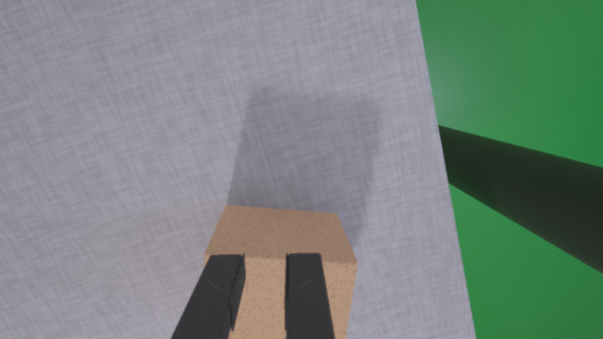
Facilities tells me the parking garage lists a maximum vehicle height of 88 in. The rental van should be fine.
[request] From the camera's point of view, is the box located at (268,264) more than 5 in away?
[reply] yes
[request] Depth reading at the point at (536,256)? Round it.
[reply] approximately 44 in
